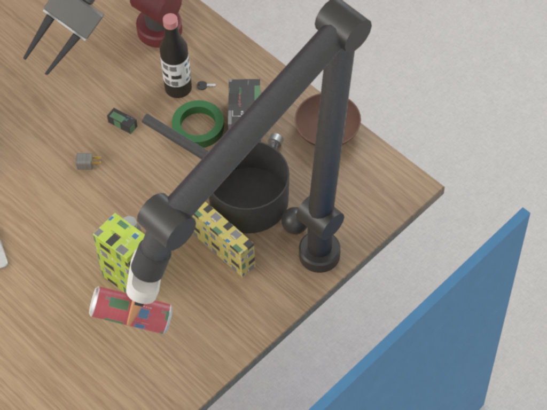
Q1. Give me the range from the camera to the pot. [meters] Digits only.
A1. 3.03

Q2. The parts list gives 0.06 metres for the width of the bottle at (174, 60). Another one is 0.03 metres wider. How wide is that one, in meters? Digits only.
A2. 0.09

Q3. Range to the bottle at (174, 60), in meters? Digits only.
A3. 3.12

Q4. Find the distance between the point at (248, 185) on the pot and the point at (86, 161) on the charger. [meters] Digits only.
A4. 0.35

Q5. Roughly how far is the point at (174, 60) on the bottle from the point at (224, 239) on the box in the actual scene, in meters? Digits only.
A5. 0.45

